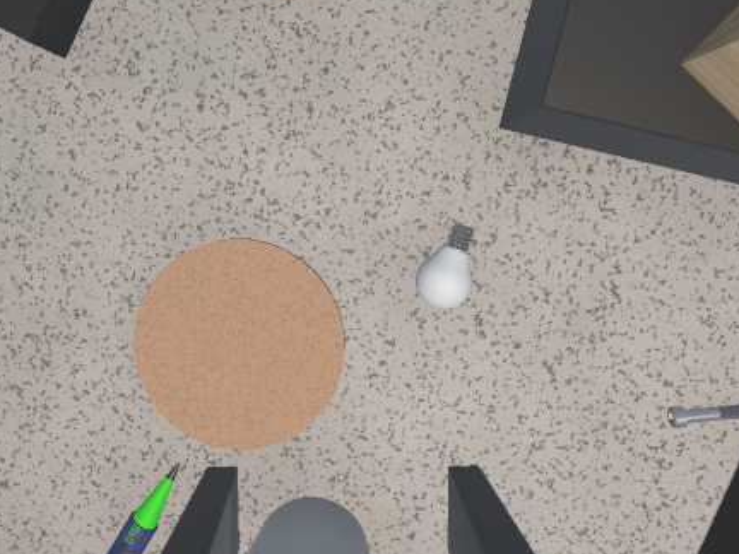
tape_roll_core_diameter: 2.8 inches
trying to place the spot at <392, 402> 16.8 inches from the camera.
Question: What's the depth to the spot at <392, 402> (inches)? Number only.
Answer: 12.9

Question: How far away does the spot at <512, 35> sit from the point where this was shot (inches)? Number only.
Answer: 12.1

